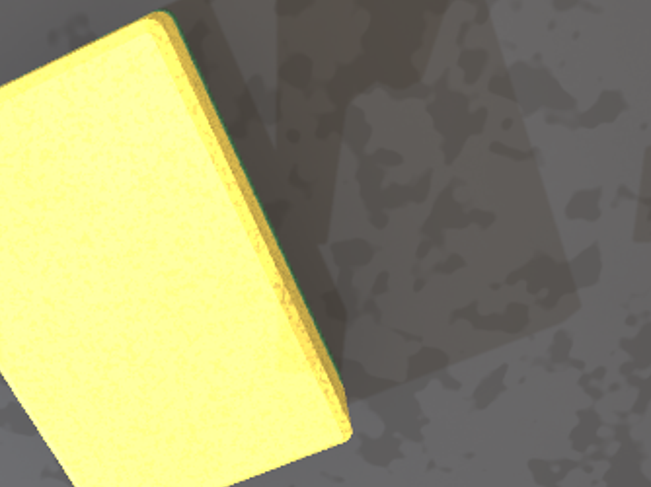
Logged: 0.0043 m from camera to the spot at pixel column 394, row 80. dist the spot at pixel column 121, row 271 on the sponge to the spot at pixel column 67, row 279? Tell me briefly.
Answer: ~0.01 m
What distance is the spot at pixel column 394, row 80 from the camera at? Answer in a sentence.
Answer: Roughly 0.169 m. The 0.0043 m figure must have the wrong number or unit.
